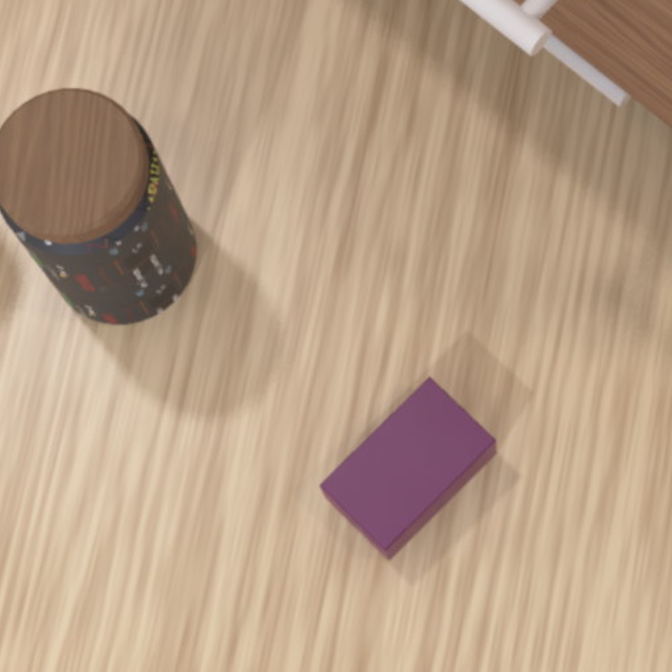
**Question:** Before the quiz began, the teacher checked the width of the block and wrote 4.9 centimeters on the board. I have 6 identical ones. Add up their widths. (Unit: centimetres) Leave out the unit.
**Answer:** 29.4

